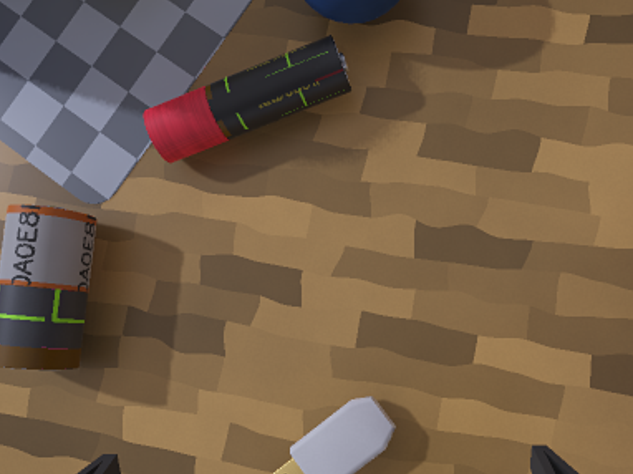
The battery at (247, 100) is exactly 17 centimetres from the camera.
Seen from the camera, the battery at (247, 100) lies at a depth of 17 centimetres.
